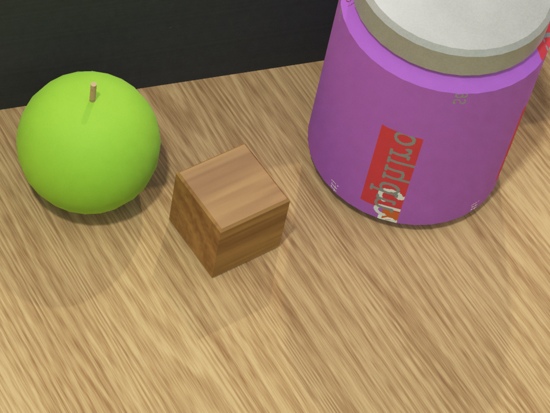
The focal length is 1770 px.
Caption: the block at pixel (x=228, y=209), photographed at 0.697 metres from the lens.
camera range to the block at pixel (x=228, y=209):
0.697 metres
